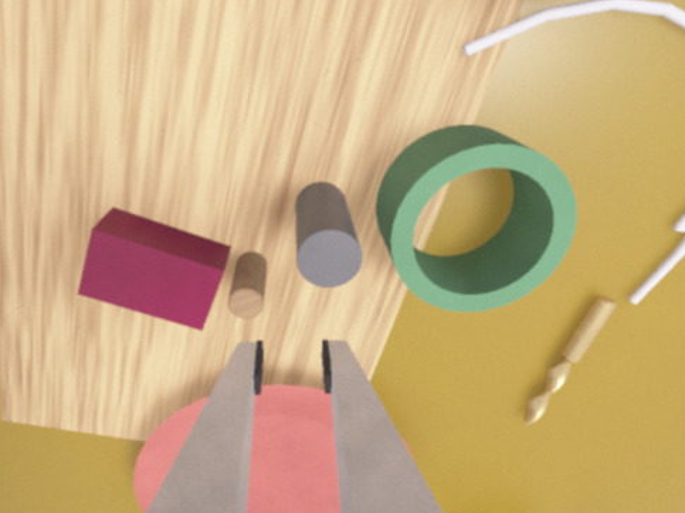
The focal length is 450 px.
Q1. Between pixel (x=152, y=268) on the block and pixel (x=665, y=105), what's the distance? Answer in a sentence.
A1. Measured point to point, pixel (x=152, y=268) on the block and pixel (x=665, y=105) are 31.6 cm apart.

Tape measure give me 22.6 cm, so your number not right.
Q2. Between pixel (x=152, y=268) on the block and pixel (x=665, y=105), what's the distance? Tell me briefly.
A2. Pixel (x=152, y=268) on the block and pixel (x=665, y=105) are 22.6 cm apart.

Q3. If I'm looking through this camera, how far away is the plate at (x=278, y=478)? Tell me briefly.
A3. The plate at (x=278, y=478) is at a depth of 28 cm.

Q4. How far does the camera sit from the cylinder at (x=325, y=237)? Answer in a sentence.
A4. The cylinder at (x=325, y=237) has a depth from the camera of 15.2 cm.

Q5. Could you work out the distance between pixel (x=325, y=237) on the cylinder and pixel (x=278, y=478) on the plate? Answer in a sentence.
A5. In the real scene, pixel (x=325, y=237) on the cylinder and pixel (x=278, y=478) on the plate are separated by 19.5 cm, point to point.

